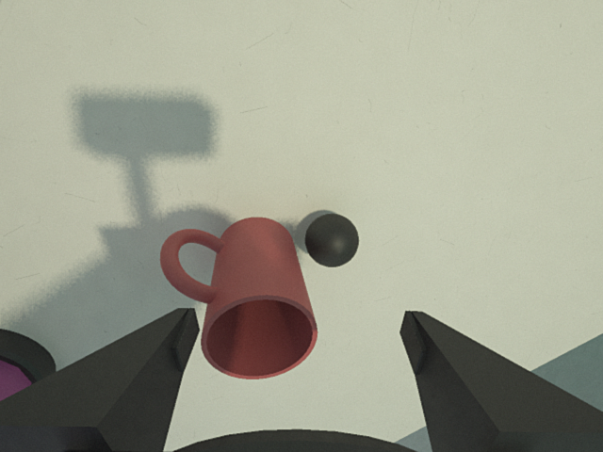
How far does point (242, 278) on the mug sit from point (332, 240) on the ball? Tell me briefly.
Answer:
7.4 centimeters or so.
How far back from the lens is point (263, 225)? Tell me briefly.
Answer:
22.2 centimeters or so.
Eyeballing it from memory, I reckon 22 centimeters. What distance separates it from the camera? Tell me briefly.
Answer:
Point (263, 225) sits about 22.2 centimeters away.
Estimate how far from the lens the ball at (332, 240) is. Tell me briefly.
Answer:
20.9 centimeters.
